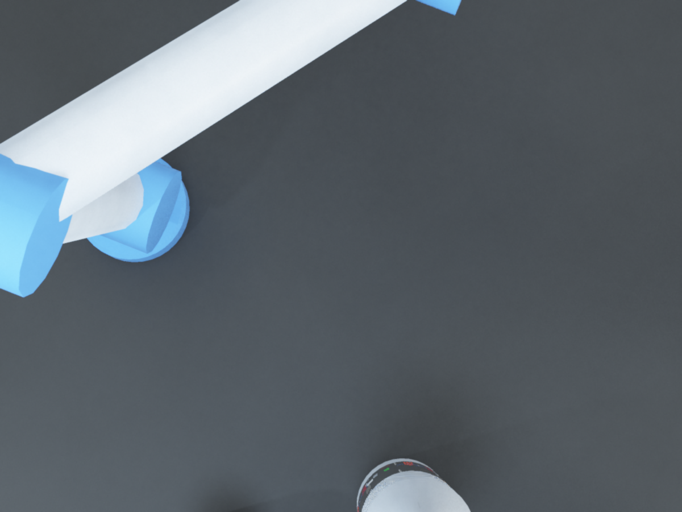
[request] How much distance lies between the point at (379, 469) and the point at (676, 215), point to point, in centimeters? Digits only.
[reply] 38.3
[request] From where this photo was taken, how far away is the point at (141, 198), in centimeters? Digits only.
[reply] 106.2
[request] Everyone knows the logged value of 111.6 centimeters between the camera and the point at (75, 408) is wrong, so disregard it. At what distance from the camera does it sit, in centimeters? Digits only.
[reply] 118
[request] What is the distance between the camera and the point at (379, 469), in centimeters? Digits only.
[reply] 112.4
